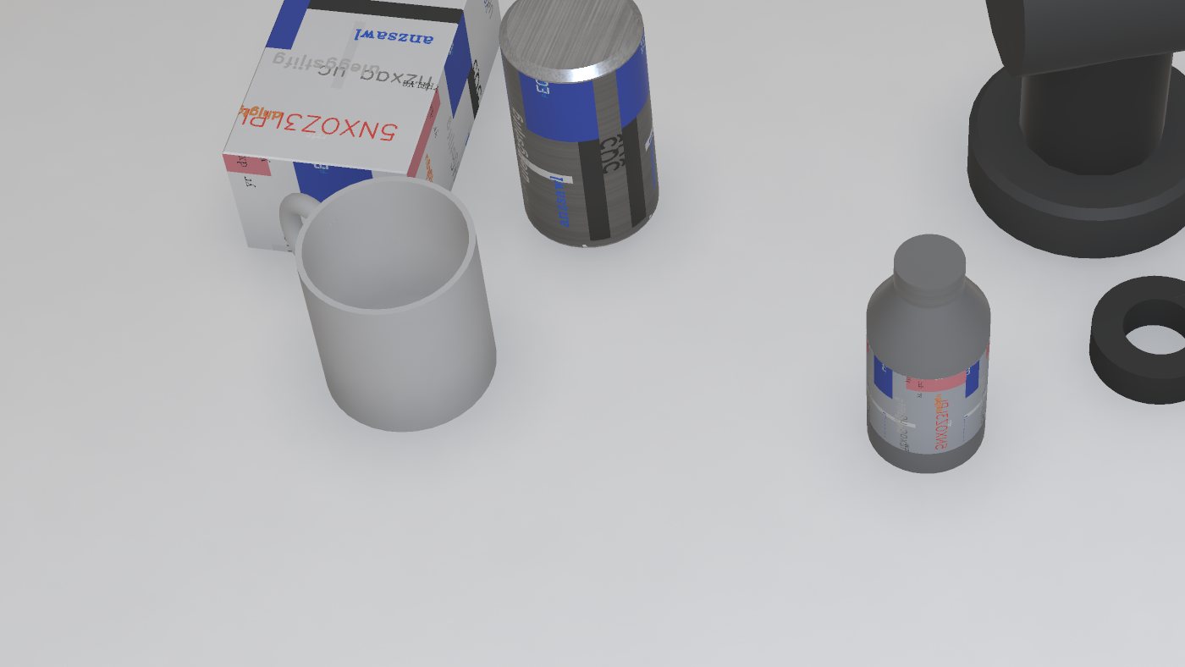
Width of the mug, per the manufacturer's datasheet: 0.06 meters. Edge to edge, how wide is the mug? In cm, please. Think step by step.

True size = 6.0 cm (as stated)
No estimate is needed, so the answer is 6.0 cm.
